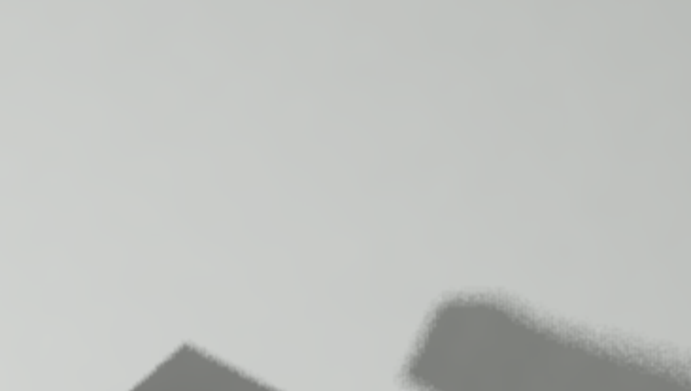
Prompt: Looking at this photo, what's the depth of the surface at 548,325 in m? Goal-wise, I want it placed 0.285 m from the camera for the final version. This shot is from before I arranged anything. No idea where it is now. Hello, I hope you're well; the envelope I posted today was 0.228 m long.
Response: About 0.268 m from the camera.

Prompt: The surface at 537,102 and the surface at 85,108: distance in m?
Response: About 0.086 m apart.

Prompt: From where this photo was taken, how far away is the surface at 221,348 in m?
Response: Looks like 0.264 m.

